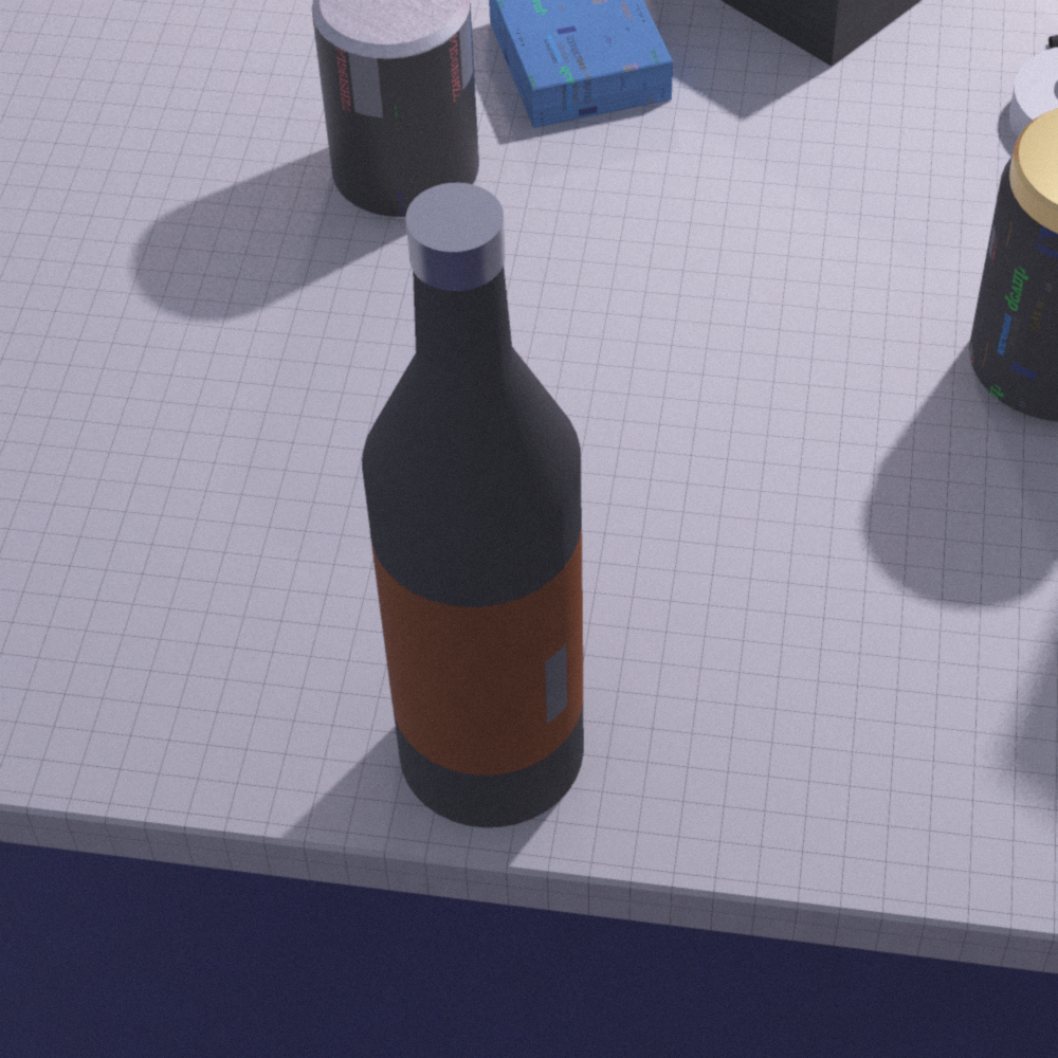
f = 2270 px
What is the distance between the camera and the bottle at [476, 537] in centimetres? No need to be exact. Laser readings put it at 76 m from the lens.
It looks closer to 76 cm, so I'd double-check that 76 m.
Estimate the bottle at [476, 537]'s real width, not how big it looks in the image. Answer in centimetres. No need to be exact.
7 cm.
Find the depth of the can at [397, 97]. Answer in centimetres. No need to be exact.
106 cm.
